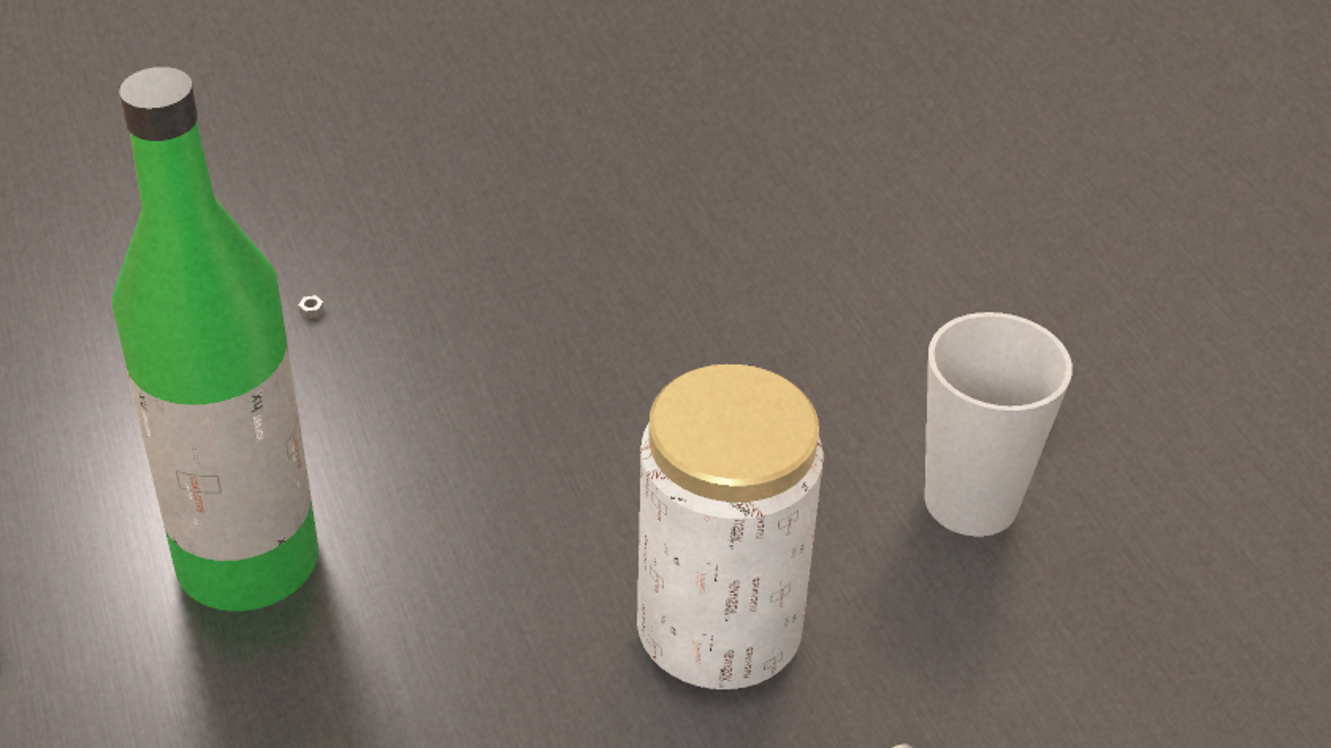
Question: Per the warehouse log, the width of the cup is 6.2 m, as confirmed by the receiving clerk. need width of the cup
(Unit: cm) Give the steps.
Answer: 6.2 m can't be right, so I'll go by the picture.
Distance ≈ 93.2 cm
Endpoints: (928, 422), (1051, 425)
Size in the image = sqrt((1051 - 928)^2 + (425 - 422)^2) = 123 px
Focal length ≈ 1830 px
Actual size = distance * size in the image / focal length = 93.2 * 123 / 1830 = 6.3 cm
